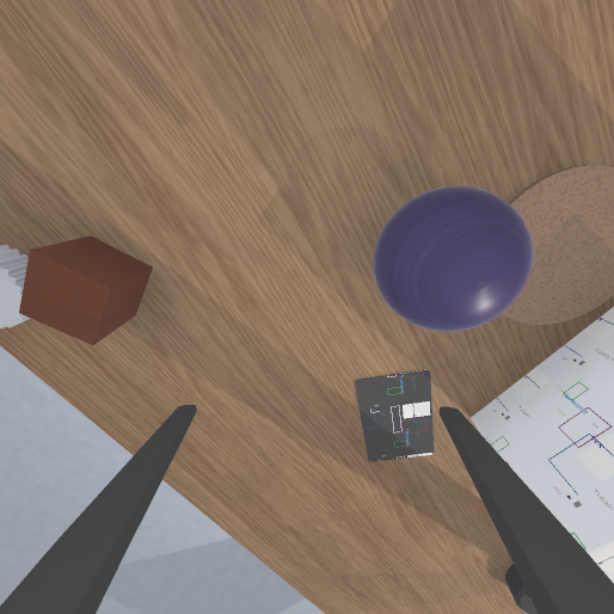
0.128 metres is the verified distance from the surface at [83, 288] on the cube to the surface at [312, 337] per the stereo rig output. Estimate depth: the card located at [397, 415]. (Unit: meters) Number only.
0.214
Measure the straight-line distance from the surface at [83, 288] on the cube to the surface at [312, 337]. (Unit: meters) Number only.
0.128
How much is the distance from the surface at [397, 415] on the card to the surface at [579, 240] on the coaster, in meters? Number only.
0.159
